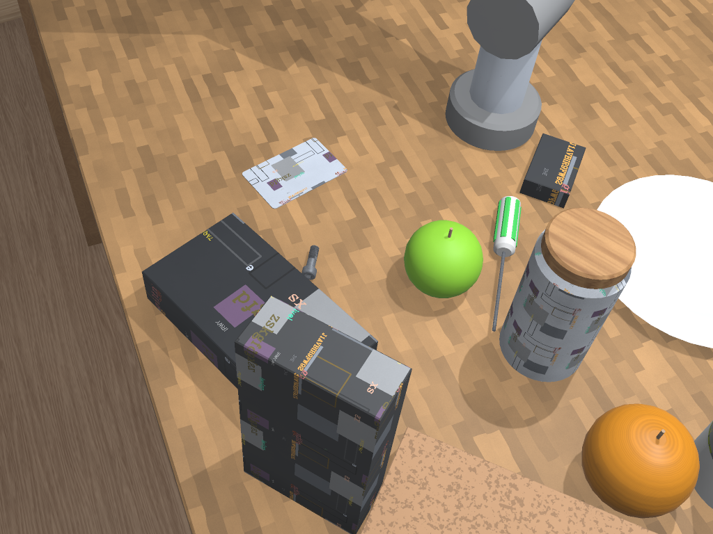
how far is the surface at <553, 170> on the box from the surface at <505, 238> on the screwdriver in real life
Estimated: 100 millimeters.
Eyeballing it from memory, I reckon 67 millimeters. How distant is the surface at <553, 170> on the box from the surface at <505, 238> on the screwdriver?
Around 100 millimeters, point to point.
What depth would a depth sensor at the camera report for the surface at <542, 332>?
625 millimeters.
